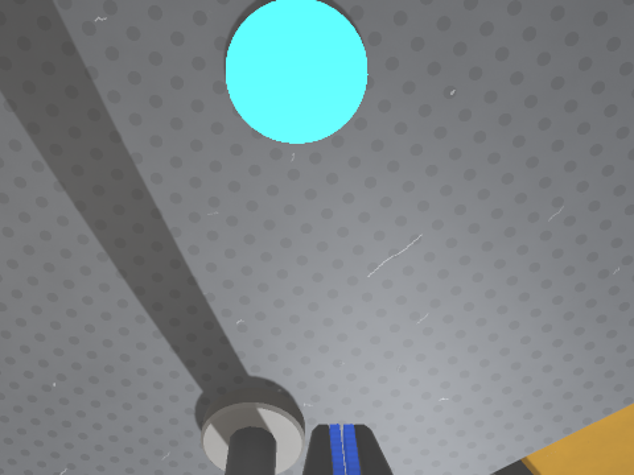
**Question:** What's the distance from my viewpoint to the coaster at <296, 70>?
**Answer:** 0.345 m

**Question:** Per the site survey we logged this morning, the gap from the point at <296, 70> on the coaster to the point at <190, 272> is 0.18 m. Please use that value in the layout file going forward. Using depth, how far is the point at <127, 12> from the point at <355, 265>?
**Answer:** 0.244 m

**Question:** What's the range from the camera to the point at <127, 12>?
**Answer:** 0.351 m

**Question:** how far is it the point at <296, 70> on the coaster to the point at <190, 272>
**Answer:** 0.18 m

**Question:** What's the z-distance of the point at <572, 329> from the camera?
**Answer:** 0.476 m

